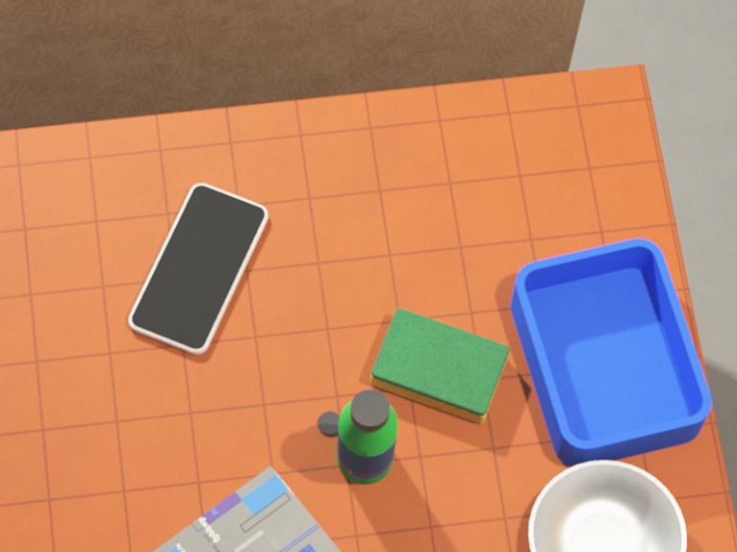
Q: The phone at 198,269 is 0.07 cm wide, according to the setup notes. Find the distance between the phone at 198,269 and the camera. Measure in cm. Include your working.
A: 0.07 cm can't be right, so I'll go by the picture.
Actual size ≈ 6.9 cm
Opposite edges: (161, 251), (236, 286)
Size in pixels = √((236 - 161)² + (286 - 251)²) = 83 px
Focal length ≈ 2370 px
Distance = focal length · actual size / size in pixels = 2370 · 6.9 / 83 = 197.0 cm
